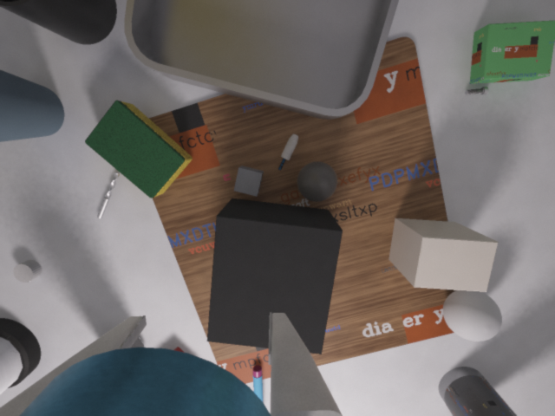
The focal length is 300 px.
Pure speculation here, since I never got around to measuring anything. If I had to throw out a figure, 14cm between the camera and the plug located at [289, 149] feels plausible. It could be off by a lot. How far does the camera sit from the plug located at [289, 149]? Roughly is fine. Maybe 33cm.
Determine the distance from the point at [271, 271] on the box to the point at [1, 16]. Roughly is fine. The distance is about 38cm.
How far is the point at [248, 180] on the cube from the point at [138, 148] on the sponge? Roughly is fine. Approximately 12cm.
